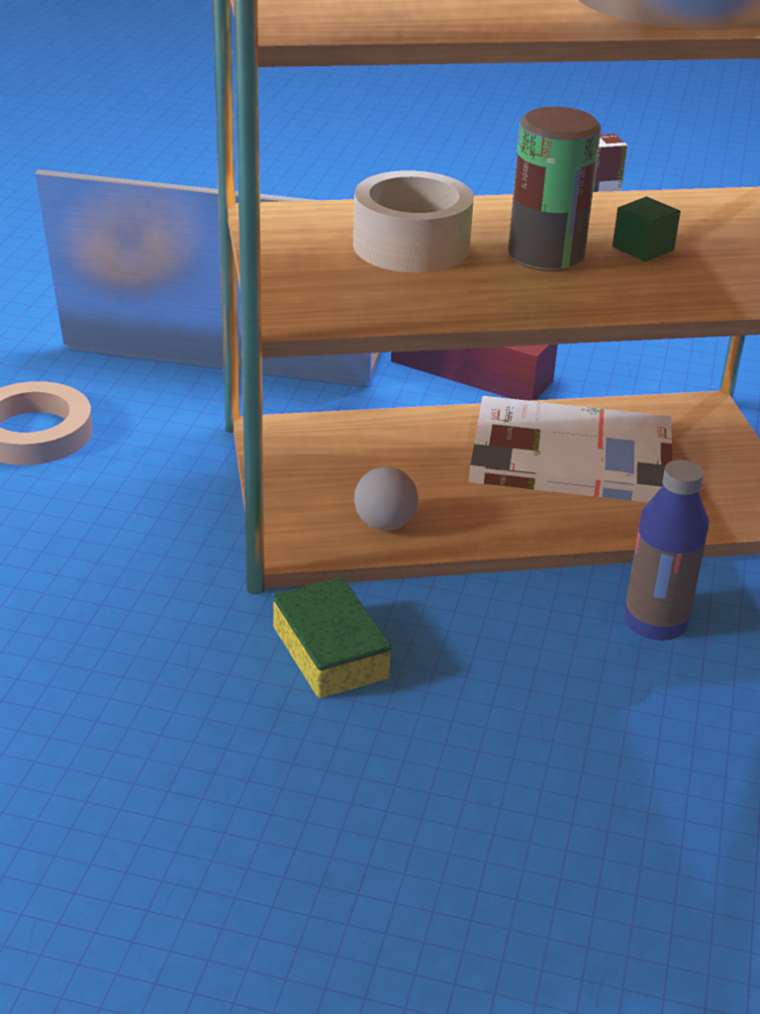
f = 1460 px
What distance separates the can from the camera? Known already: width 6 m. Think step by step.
6 m can't be right, so I'll go by the picture.
True size ≈ 6.5 cm
Endpoints: (513, 185), (592, 192)
Size in the image = √((592 - 513)² + (192 - 185)²) = 79 px
Depth = focal length · true size / size in the image = 1460 · 6.5 / 79 = 120.1 cm
